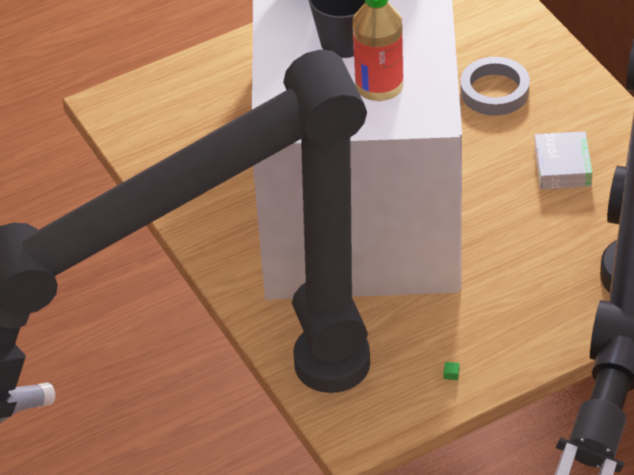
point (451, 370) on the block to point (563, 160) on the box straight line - 0.42 m
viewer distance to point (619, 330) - 3 m
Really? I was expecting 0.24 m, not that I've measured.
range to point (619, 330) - 3 m
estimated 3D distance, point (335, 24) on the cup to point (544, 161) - 0.46 m
